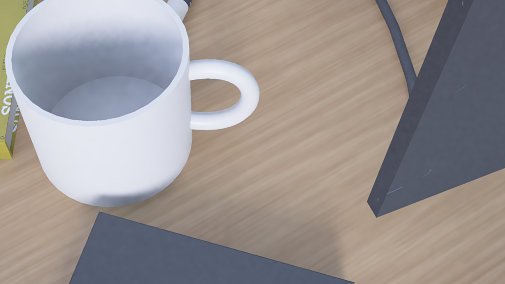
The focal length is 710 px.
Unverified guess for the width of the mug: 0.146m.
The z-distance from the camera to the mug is 0.436m.
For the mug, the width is 0.101m.
